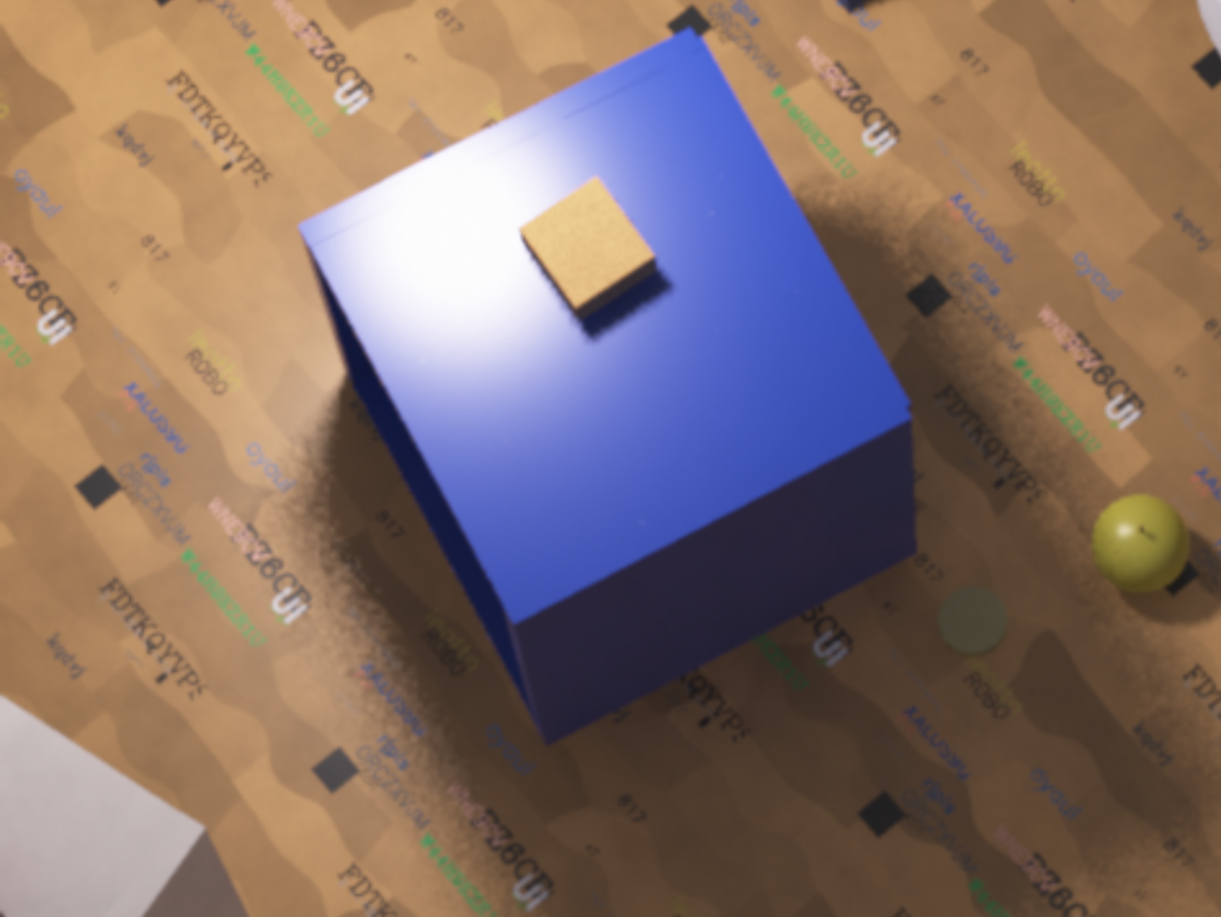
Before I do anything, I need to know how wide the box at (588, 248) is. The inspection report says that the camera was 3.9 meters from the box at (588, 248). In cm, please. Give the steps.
Distance = 390.0 cm (your figure)
Opposite edges: (546, 277), (626, 220)
Apparent size = √((626 − 546)² + (277 − 220)²) = 98 px
Focal length ≈ 6250 px
True size = distance × apparent size ÷ focal length = 390.0 × 98 ÷ 6250 = 6.1 cm
